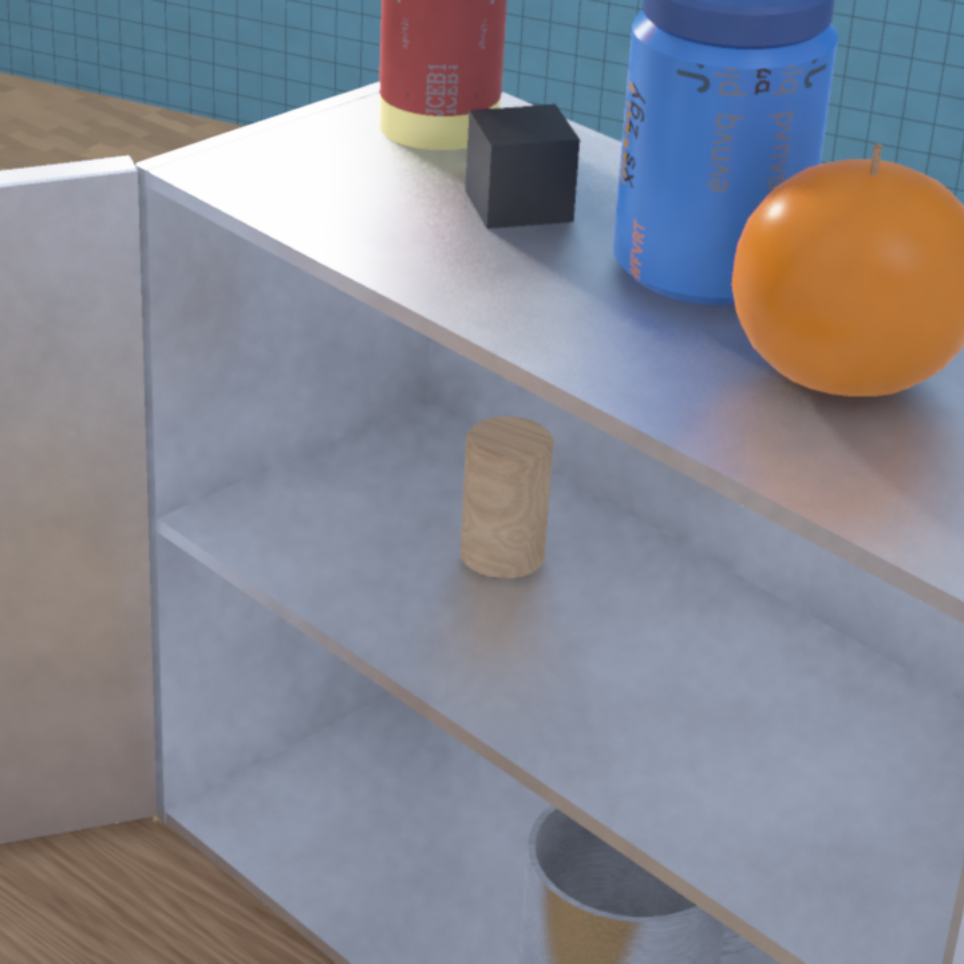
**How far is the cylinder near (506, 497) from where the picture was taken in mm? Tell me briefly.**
I'd estimate 980 mm.

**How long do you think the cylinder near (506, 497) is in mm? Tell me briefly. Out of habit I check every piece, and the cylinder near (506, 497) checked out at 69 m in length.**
69 m can't be right. It looks like about 69 mm.

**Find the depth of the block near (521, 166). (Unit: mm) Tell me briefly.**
896 mm, roughly.

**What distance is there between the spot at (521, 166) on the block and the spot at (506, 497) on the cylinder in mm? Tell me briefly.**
Roughly 152 mm in a straight line.

